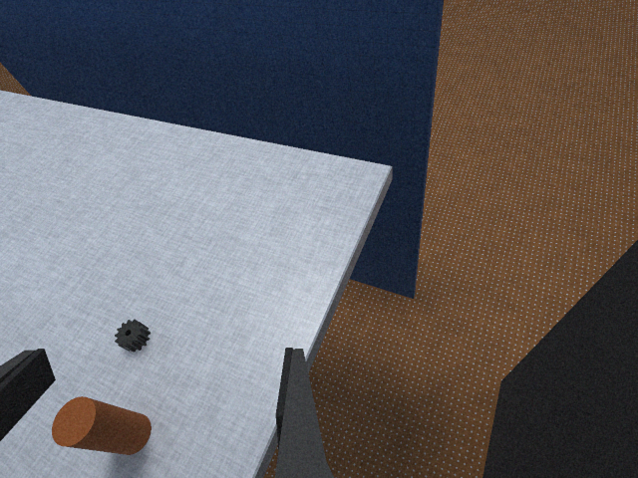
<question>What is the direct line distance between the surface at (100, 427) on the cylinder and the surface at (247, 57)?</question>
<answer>about 62.9 centimetres</answer>
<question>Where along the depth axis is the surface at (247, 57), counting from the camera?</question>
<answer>about 70.4 centimetres</answer>
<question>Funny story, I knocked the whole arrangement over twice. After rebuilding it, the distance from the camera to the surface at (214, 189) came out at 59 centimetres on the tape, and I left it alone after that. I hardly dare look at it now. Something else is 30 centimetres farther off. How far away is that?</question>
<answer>89 centimetres</answer>
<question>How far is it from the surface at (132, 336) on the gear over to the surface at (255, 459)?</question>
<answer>about 20.3 centimetres</answer>
